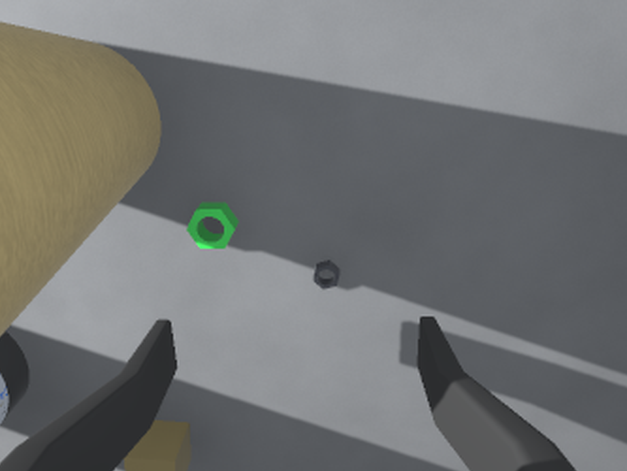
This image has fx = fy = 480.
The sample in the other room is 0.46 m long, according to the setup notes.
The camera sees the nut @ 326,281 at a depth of 0.19 m.
